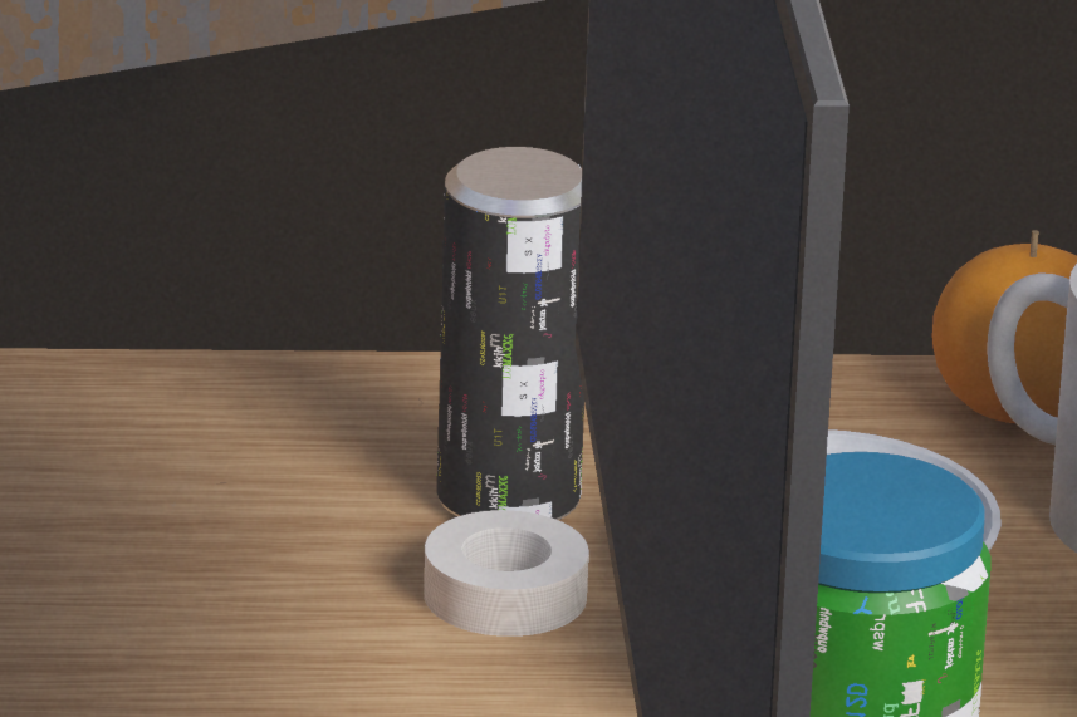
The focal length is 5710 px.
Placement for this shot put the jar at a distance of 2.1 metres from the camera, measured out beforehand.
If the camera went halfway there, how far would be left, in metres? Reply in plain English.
That comes to 1.05 metres.

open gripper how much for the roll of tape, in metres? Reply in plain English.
The roll of tape measures 0.06 metres across.

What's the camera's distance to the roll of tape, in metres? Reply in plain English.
The range from the camera to the roll of tape is 2.26 metres.

